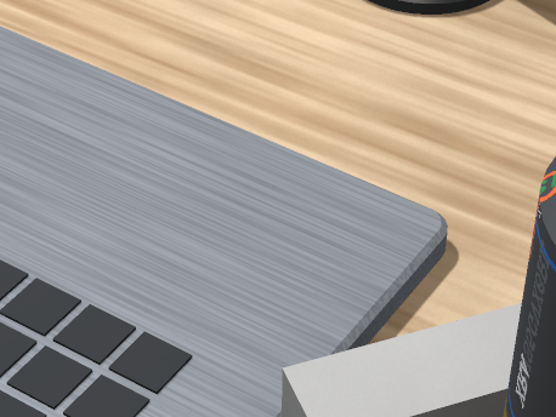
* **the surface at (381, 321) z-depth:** 0.438 m
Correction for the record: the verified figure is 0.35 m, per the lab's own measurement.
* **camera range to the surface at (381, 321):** 0.35 m
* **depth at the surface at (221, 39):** 0.438 m
